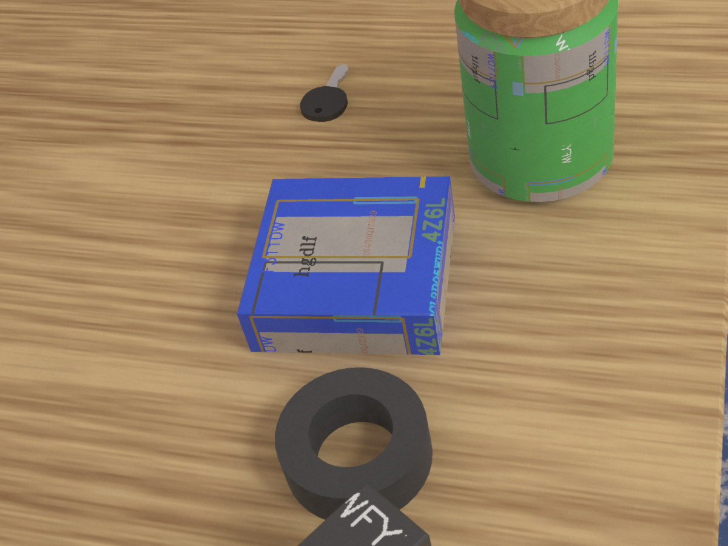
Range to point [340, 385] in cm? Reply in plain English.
Point [340, 385] has a depth from the camera of 42.1 centimetres.

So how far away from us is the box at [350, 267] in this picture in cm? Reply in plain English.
Seen from the camera, the box at [350, 267] lies at a depth of 45 centimetres.

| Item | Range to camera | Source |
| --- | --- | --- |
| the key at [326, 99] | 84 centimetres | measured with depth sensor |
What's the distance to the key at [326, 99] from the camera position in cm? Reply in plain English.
The distance between the lens and the key at [326, 99] is 84 centimetres.

